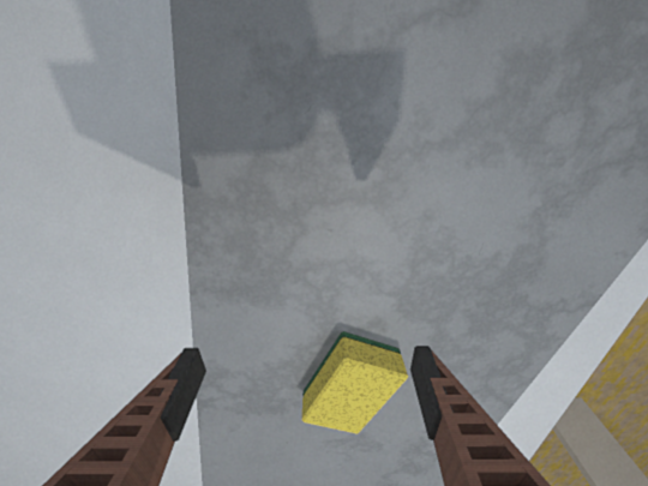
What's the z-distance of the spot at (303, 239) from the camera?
Approximately 21cm
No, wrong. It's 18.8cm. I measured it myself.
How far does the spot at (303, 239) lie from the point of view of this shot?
18.8cm
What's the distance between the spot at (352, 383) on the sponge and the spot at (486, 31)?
Approximately 22cm
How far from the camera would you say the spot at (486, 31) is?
Approximately 13.8cm
